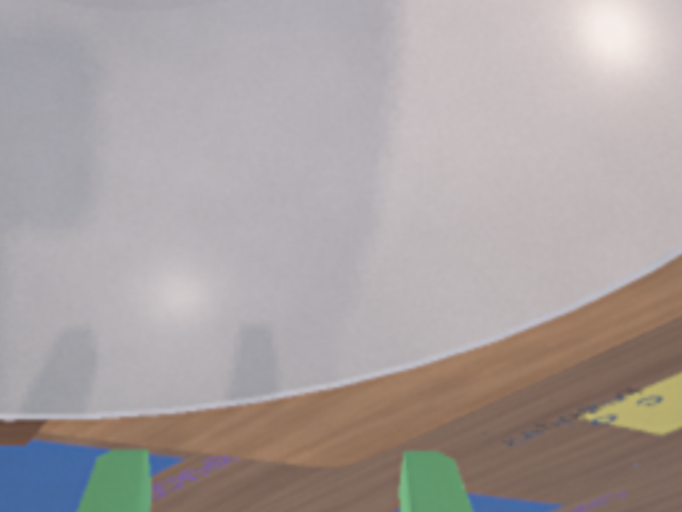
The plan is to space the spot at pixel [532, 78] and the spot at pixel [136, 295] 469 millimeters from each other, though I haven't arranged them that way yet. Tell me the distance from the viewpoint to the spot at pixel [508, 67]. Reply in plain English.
210 millimeters, roughly.
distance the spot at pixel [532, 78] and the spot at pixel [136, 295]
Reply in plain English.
approx 82 millimeters
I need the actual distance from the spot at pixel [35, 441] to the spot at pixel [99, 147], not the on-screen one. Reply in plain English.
I'd say 207 millimeters.
